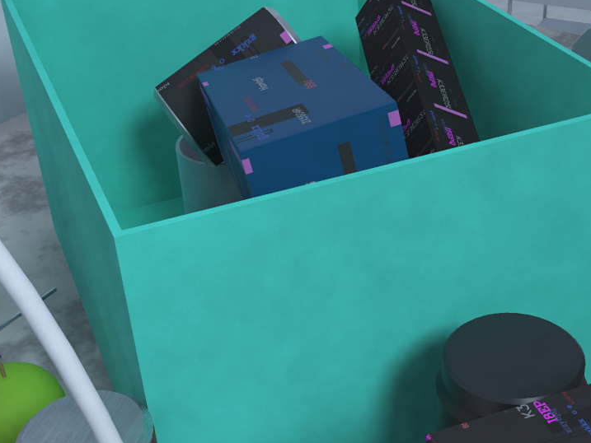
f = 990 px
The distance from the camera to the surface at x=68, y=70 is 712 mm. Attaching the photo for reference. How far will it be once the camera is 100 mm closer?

612 mm

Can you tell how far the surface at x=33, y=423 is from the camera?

430 mm

